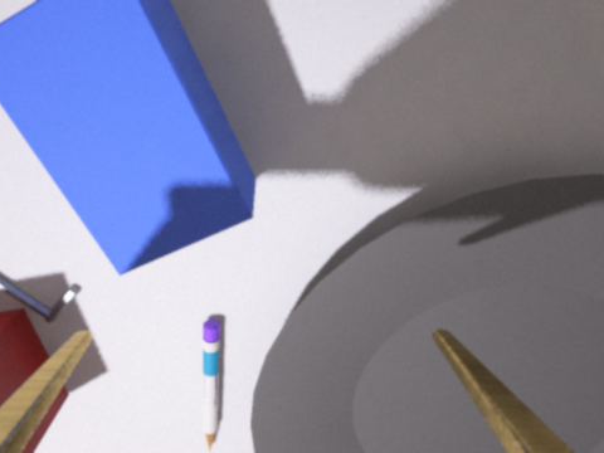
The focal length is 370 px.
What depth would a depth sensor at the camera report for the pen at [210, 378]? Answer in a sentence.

The range from the camera to the pen at [210, 378] is 17.8 cm.

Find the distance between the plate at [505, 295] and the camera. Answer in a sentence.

The distance between the lens and the plate at [505, 295] is 17.9 cm.

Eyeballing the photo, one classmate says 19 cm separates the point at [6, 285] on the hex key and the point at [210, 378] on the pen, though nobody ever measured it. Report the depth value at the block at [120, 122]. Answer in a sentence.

The block at [120, 122] sits 9.4 cm from the camera.

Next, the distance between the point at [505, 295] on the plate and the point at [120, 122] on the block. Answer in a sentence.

The direct distance between the point at [505, 295] on the plate and the point at [120, 122] on the block works out to 17.4 cm.

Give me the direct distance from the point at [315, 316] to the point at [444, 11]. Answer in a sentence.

Measured point to point, the point at [315, 316] and the point at [444, 11] are 12.4 cm apart.

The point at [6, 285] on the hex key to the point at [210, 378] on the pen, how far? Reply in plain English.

Straight-line distance, the point at [6, 285] on the hex key to the point at [210, 378] on the pen: 10.4 cm.

